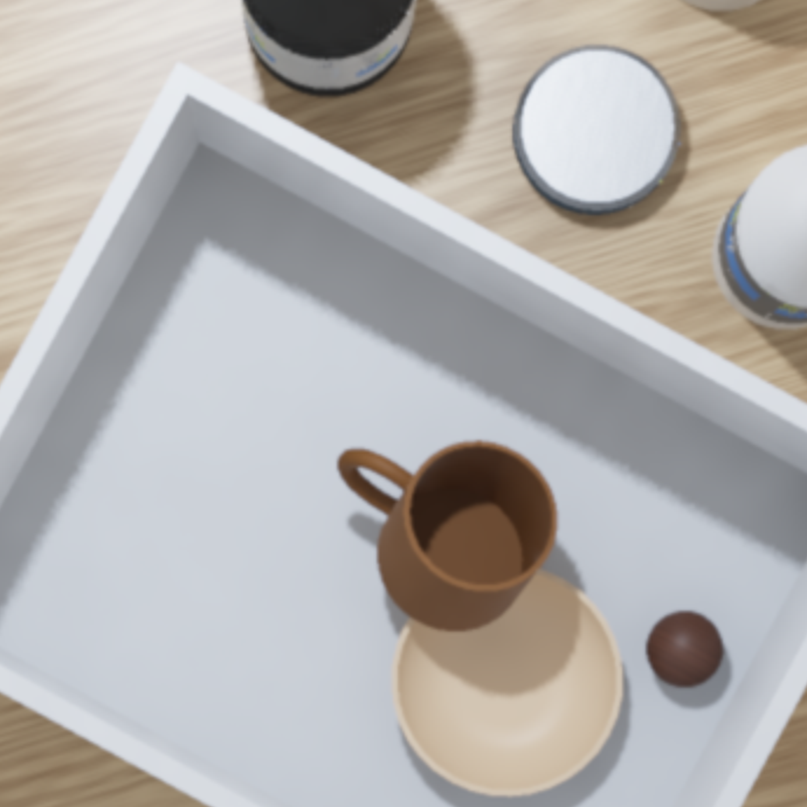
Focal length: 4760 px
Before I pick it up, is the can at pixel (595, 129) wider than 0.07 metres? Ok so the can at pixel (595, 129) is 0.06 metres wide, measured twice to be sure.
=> nope
